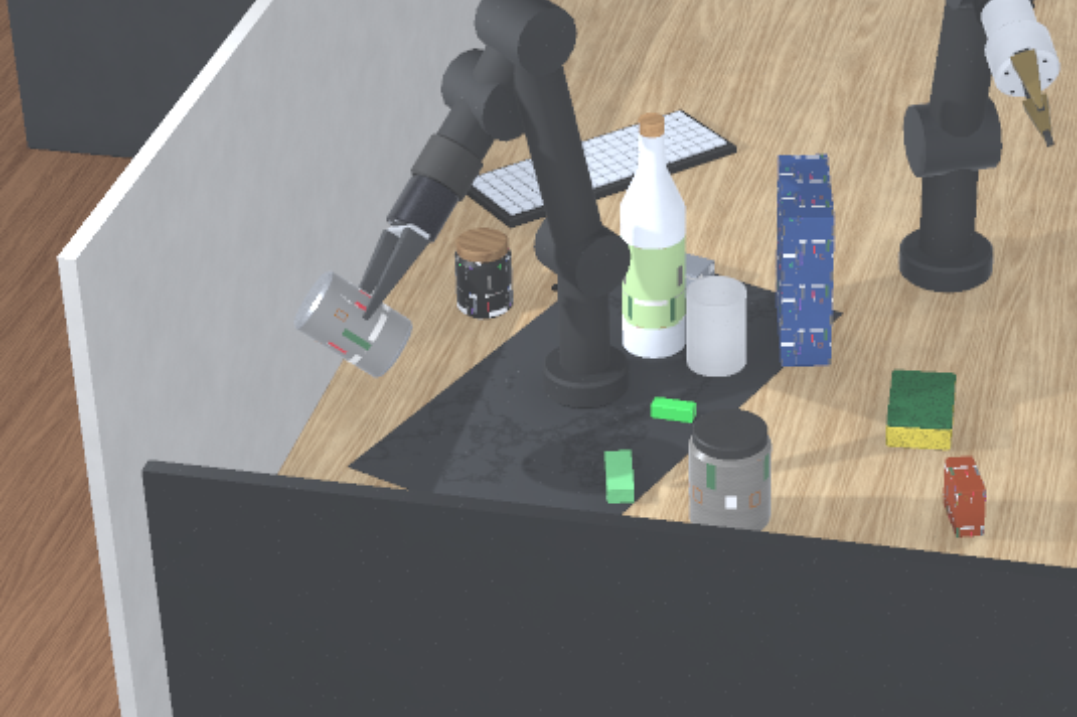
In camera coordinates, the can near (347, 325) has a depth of 3.11 meters.
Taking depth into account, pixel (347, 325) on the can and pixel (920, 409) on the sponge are 0.67 meters apart.
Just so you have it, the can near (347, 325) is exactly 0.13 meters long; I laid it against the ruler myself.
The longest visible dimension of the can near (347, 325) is 0.13 meters.
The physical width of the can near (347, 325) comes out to 0.08 meters.
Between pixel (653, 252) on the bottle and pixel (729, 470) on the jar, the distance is 0.43 meters.
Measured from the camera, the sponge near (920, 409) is 3.6 meters away.
